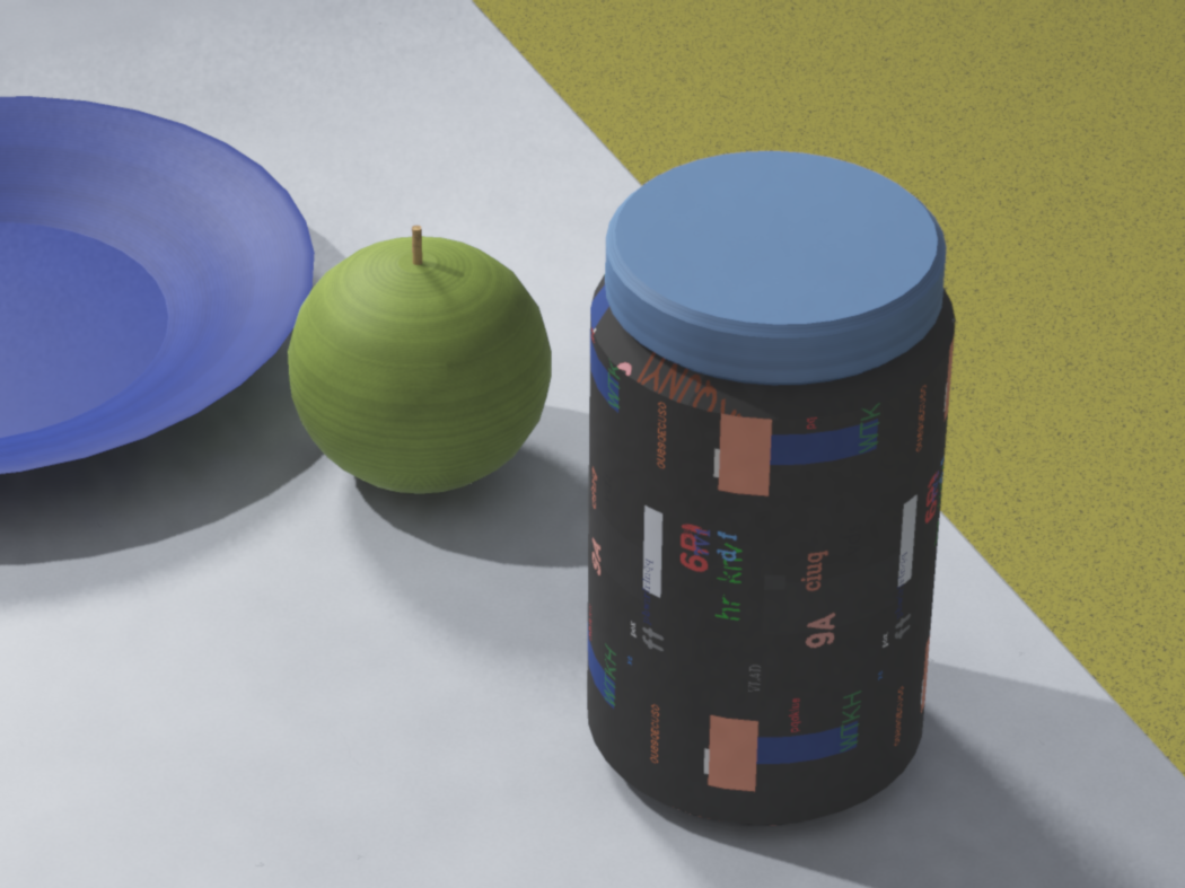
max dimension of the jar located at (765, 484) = 149 millimetres
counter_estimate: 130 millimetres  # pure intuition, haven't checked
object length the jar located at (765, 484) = 149 millimetres
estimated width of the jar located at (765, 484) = 76 millimetres
